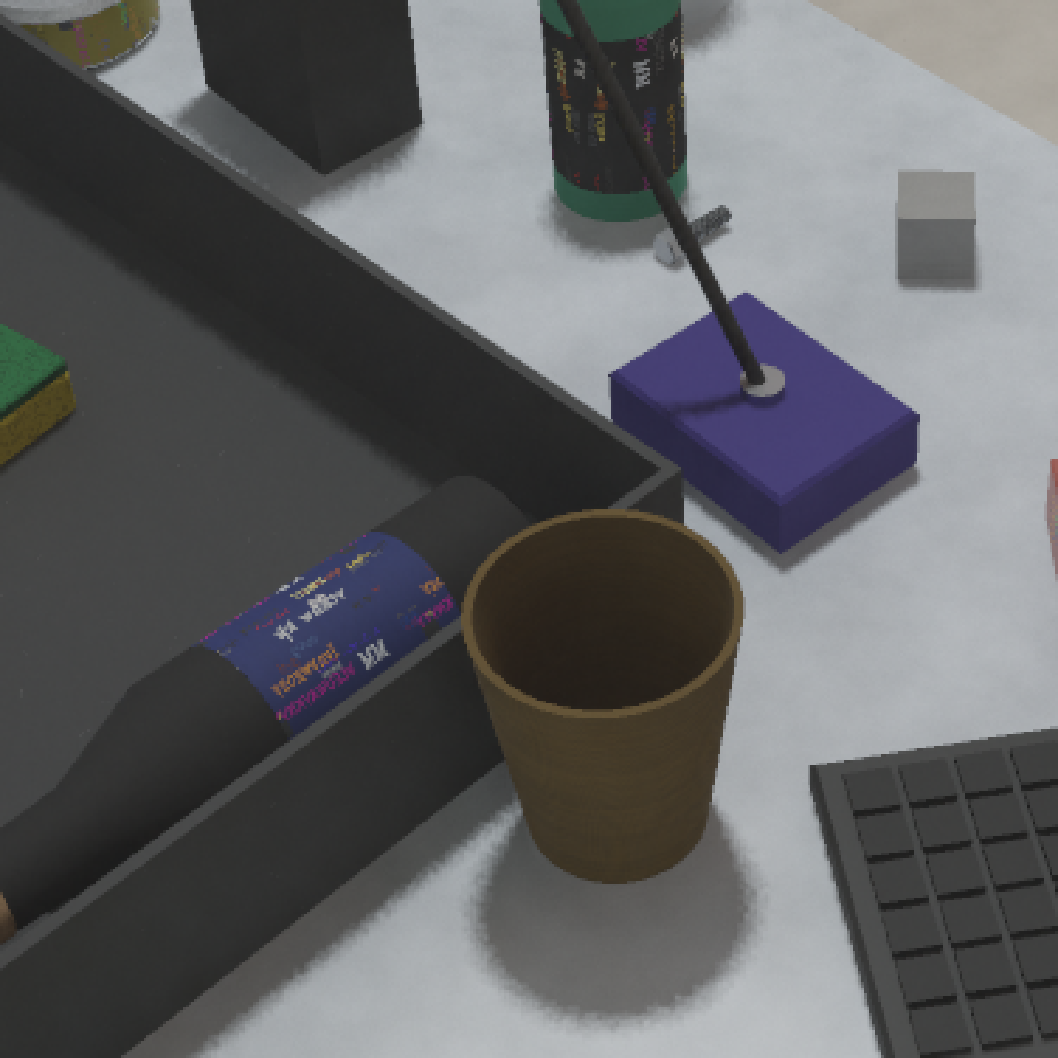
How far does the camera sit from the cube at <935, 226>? 1060 mm.
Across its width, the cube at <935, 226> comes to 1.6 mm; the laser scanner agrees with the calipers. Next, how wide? That 1.6 mm doesn't fit this picture. I'd estimate 31 mm.
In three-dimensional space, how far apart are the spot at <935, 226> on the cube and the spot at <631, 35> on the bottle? 142 mm.
